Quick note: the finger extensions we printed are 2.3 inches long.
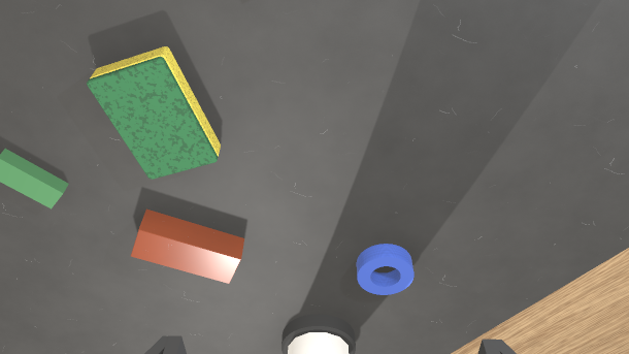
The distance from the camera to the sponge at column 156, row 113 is 18 inches.
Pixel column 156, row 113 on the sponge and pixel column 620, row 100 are 15 inches apart.
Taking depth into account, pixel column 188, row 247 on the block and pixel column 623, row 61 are 16 inches apart.
